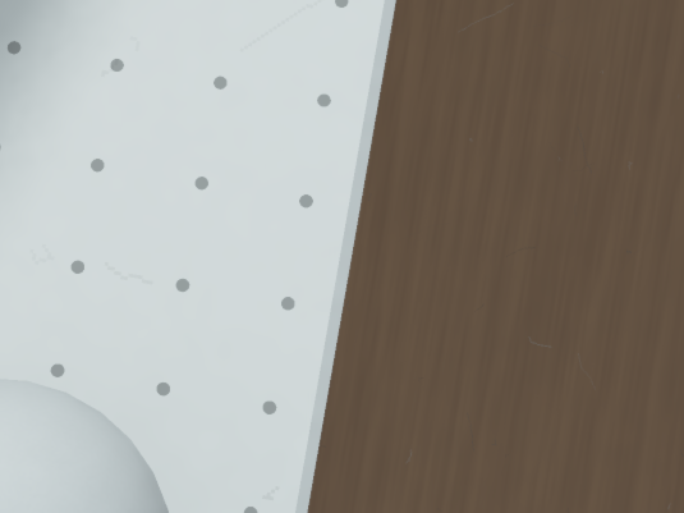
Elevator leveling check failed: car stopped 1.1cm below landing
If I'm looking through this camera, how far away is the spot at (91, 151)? In camera coordinates, the spot at (91, 151) has a depth of 43.3cm.
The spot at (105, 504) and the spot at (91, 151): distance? The Euclidean distance from the spot at (105, 504) to the spot at (91, 151) measures 8.4cm.
